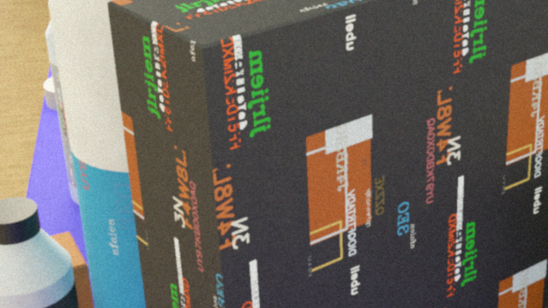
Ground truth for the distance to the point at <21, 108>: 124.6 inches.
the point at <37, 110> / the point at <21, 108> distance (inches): 2.3
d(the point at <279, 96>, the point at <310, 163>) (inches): 1
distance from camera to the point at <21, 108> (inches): 124.6
